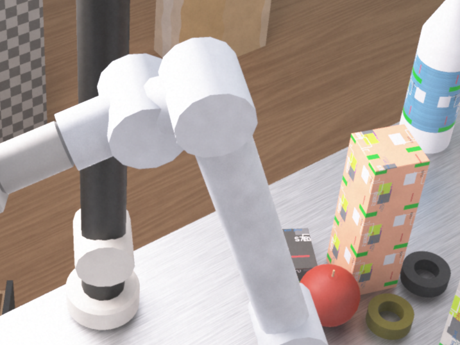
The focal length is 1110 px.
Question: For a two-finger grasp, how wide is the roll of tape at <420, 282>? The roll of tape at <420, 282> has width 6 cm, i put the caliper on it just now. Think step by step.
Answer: Actual size ≈ 6.0 cm (given)
No estimate is needed, so the answer is 6.0 cm.
